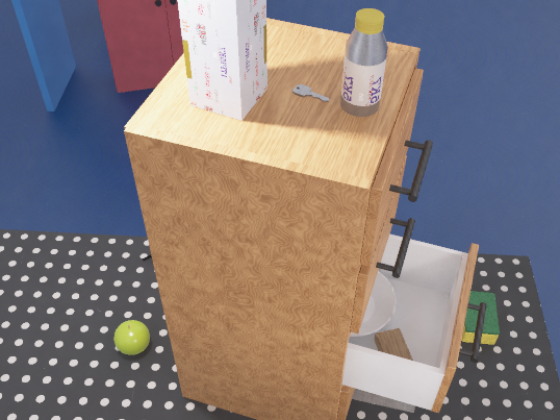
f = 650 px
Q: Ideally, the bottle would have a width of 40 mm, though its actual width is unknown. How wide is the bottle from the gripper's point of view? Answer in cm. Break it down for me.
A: Depth ≈ 71.2 cm
Edges: (345, 60), (384, 64)
Apparent span = √((384 - 345)² + (64 - 60)²) = 39 px
Physical span = depth · apparent span / focal length = 71.2 · 39 / 650 = 4.3 cm
